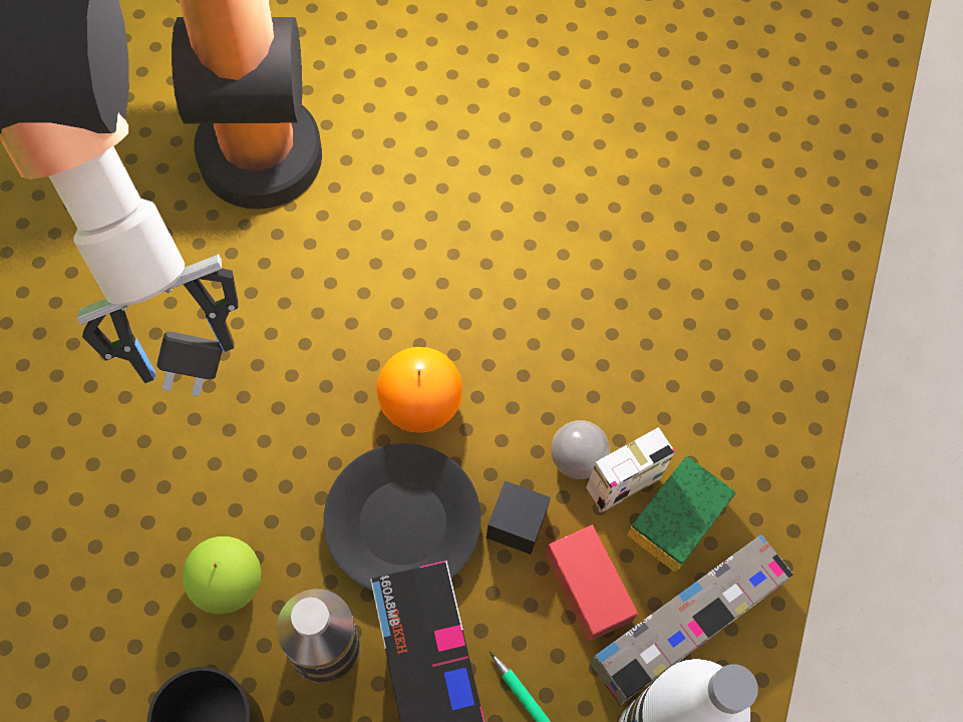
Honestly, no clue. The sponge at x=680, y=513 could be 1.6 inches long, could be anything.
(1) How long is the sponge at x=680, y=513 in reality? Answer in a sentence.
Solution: The true length of the sponge at x=680, y=513, not its pixel size, is 3.7 inches.
